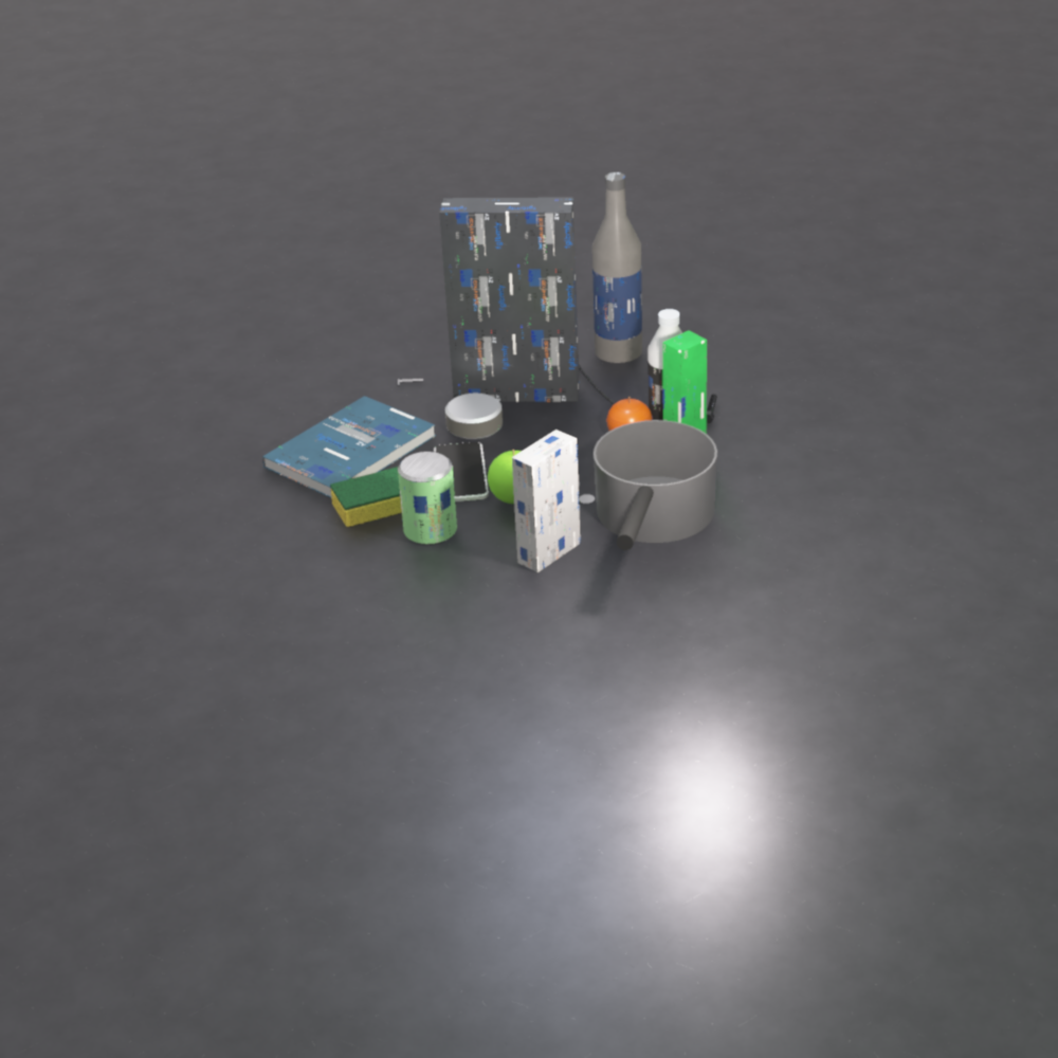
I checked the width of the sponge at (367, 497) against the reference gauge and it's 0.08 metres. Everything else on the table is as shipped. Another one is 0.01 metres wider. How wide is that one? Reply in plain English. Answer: Going by the figure you gave, it's 0.09 metres.
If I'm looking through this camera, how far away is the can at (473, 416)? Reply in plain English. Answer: Seen from the camera, the can at (473, 416) lies at a depth of 2.46 metres.
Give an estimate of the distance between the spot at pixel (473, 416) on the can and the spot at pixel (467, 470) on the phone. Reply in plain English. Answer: A string stretched from the spot at pixel (473, 416) on the can to the spot at pixel (467, 470) on the phone would measure 0.09 metres.
